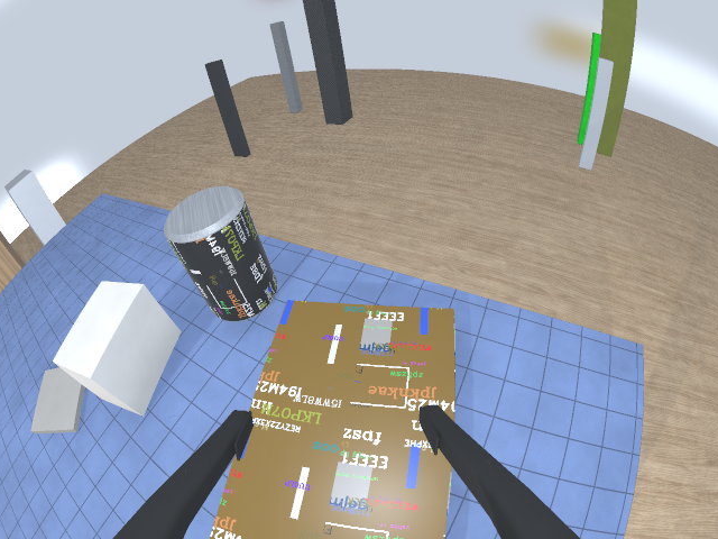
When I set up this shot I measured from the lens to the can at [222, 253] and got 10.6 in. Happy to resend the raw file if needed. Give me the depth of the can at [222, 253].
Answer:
10.6 in
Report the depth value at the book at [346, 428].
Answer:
About 9 in
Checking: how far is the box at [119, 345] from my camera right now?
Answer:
About 9.4 in
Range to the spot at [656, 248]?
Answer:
About 57 in
